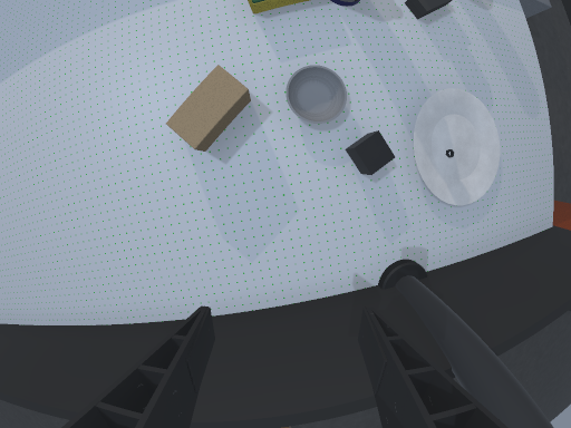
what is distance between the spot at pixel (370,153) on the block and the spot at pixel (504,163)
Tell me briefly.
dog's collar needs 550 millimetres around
Just about 318 millimetres.
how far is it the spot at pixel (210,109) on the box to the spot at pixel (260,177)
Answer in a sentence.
My estimate is 125 millimetres.
